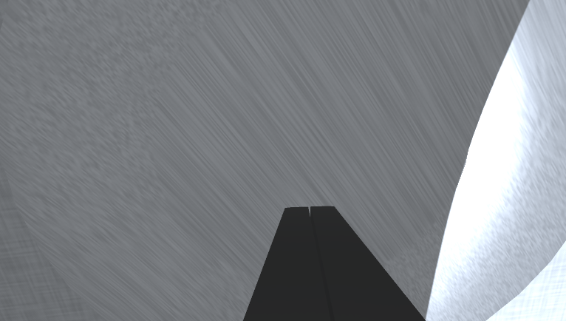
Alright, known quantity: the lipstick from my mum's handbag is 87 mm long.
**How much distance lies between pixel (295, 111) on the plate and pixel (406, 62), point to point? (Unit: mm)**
around 47mm

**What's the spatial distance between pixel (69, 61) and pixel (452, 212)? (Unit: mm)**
around 169mm

